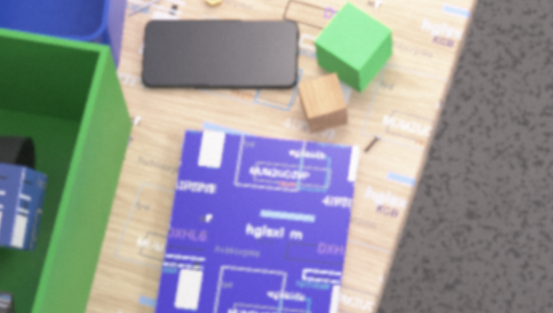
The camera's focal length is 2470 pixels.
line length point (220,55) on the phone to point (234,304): 0.25 m.
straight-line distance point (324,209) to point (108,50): 0.26 m.
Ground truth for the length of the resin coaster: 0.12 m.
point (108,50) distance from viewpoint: 2.17 m.
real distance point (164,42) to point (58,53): 0.18 m.
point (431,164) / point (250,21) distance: 0.67 m.
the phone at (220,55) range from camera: 2.34 m.
